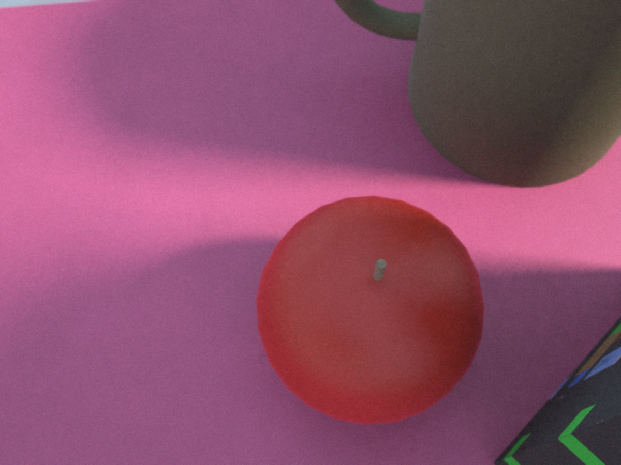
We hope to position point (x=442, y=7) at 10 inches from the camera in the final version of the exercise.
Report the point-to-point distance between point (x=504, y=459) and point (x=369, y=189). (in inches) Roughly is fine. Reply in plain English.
Measured in 3D, the distance from point (x=504, y=459) to point (x=369, y=189) is 4 inches.
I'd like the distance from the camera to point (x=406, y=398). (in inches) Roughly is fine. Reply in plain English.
The range from the camera to point (x=406, y=398) is 8 inches.
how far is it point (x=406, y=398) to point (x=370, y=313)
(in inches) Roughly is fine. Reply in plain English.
A straight line from point (x=406, y=398) to point (x=370, y=313) would be 1 inch long.
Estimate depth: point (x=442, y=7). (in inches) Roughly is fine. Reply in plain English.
Along the camera's viewing axis, point (x=442, y=7) is 9 inches out.
